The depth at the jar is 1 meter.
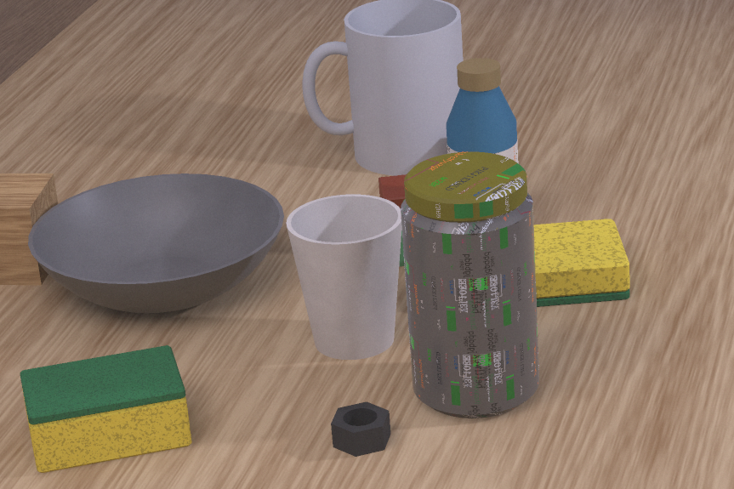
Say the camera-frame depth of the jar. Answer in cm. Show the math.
Distance from the camera = 100.0 cm (given)
No estimate is needed, so the answer is 100.0 cm.
